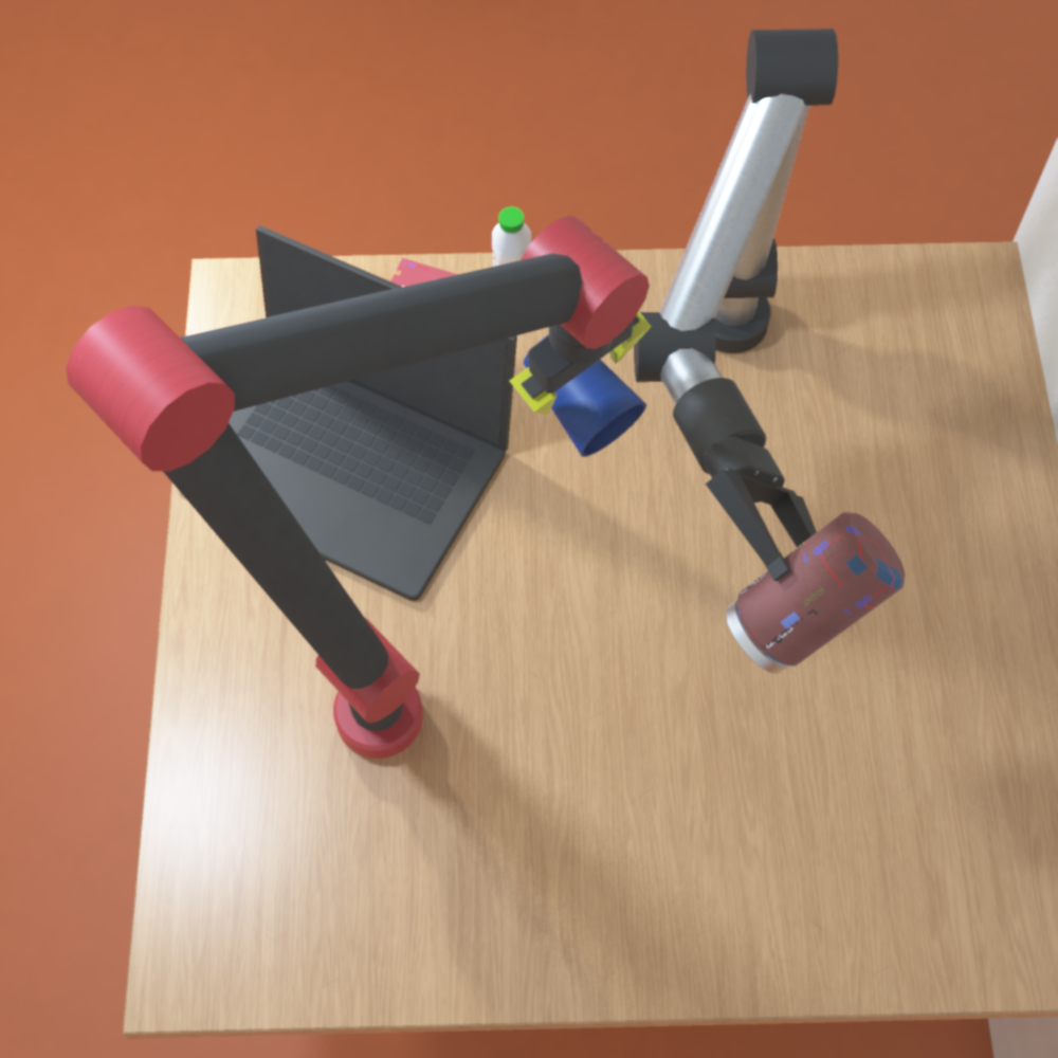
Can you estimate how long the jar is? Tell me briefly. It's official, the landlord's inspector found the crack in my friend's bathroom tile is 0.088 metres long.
The longest visible dimension of the jar is 0.16 metres.
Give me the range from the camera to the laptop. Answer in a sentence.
The camera sees the laptop at a depth of 1.91 metres.
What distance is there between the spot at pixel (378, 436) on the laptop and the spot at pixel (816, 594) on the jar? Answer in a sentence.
The segment joining the spot at pixel (378, 436) on the laptop and the spot at pixel (816, 594) on the jar has a length of 0.68 metres.
